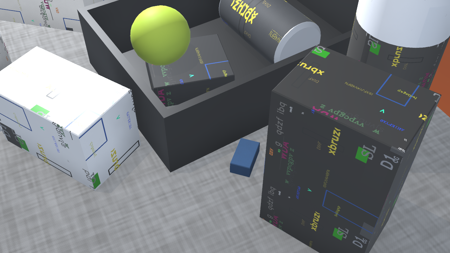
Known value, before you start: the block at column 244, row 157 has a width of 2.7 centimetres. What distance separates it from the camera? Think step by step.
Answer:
Physical size = 2.7 cm (from the question)
Opposite edges: (234, 153), (255, 161)
Size in the image = √((255 − 234)² + (161 − 153)²) = 22 px
Focal length ≈ 500 px
Depth = focal length × physical size / size in the image = 500 × 2.7 / 22 = 61.4 cm
